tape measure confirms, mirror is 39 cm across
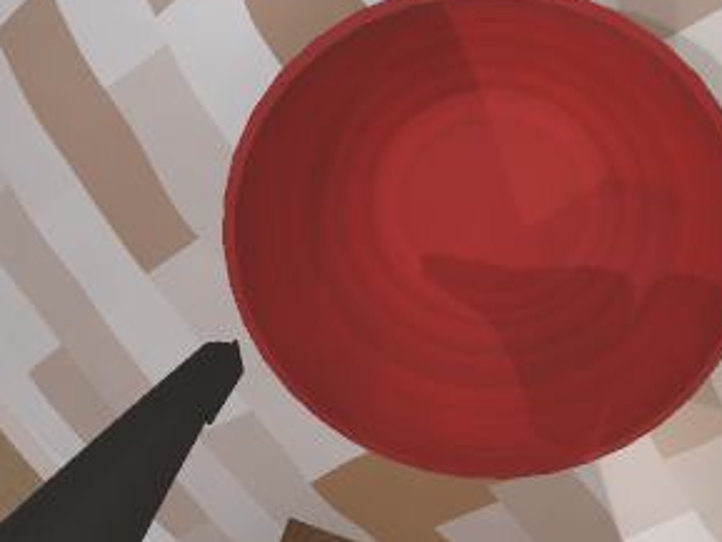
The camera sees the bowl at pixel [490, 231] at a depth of 18 cm.
